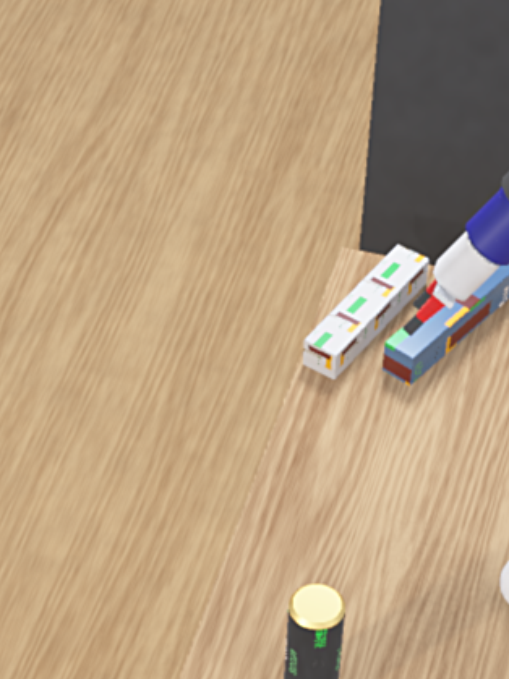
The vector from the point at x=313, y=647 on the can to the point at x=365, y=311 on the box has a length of 0.53m.
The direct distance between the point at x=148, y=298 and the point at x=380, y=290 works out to 1.26m.
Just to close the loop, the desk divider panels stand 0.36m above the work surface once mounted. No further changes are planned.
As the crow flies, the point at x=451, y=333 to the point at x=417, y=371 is 0.06m.
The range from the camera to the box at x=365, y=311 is 2.54m.
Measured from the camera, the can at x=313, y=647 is 2.12m away.
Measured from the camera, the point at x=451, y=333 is 2.53m away.
